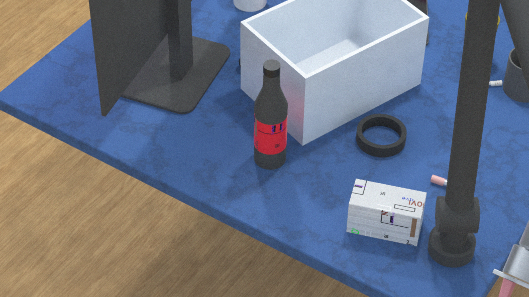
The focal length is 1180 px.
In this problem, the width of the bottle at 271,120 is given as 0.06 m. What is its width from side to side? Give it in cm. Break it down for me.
Real size = 6.0 cm (from the question)
So the width is 6.0 cm.
